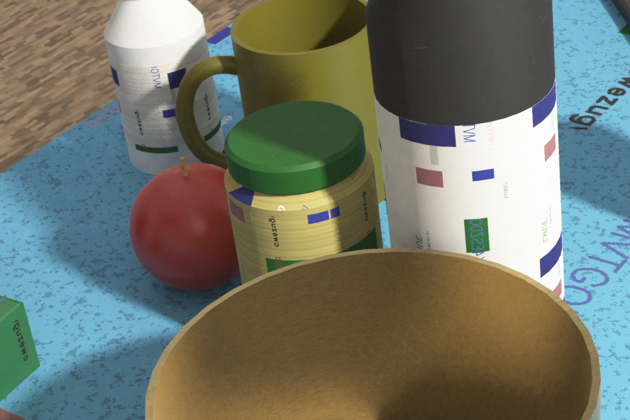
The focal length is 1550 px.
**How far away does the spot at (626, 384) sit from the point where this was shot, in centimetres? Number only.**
70

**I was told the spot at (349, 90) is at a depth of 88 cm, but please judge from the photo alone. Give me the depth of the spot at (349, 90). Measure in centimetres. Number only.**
81

